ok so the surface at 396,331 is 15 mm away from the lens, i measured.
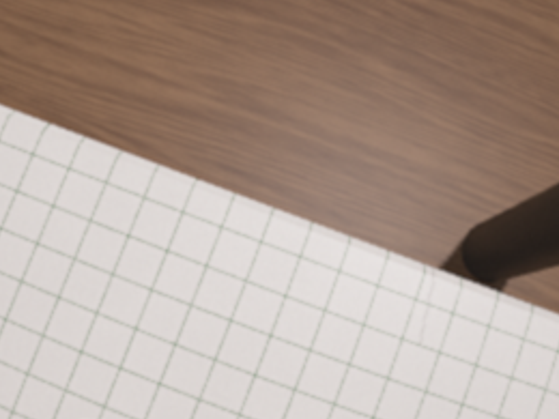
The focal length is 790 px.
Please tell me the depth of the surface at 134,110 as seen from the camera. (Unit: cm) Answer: 110.8cm
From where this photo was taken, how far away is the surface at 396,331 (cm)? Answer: It looks closer to 15.4cm, so I'd double-check that 15 mm.
